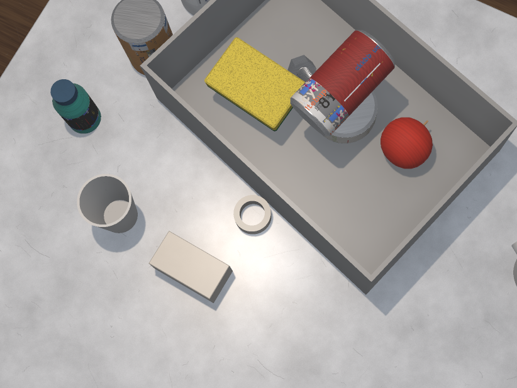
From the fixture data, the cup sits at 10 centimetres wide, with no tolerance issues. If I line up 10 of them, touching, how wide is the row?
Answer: 100 centimetres
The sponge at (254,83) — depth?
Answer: 157 centimetres
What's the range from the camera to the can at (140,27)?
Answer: 152 centimetres
